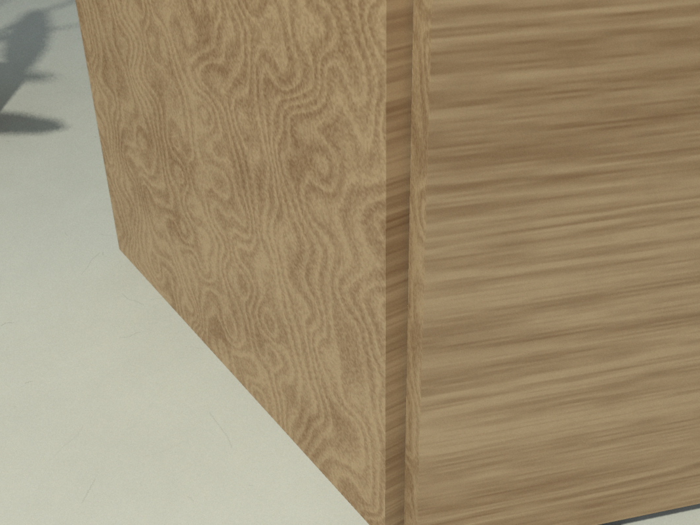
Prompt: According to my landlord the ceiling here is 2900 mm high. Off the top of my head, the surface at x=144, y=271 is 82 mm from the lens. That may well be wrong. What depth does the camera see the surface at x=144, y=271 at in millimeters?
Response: 420

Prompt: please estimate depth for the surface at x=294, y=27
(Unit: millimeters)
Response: 234

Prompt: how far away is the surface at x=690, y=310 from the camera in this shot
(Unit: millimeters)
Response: 248

